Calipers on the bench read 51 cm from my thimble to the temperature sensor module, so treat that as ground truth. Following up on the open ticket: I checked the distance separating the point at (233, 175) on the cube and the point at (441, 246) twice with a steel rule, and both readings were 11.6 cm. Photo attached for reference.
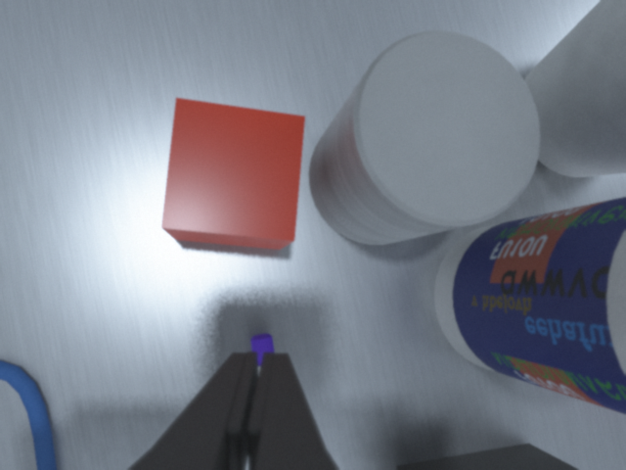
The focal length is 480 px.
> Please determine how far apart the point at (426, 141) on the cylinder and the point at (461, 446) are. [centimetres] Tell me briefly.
I get 15.7 centimeters.
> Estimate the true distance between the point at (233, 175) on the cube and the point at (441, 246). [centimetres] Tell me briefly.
11.6 centimeters
